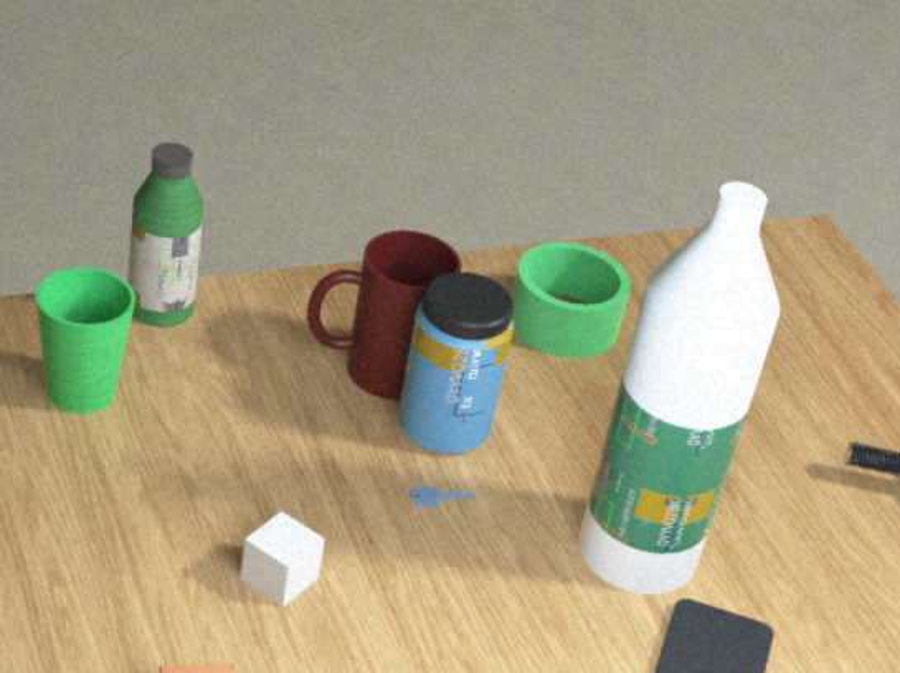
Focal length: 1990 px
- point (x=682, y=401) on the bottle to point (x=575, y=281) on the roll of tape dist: 0.38 m
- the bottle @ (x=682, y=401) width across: 0.09 m
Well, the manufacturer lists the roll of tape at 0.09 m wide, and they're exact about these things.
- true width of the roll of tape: 0.09 m
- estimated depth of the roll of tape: 1.69 m
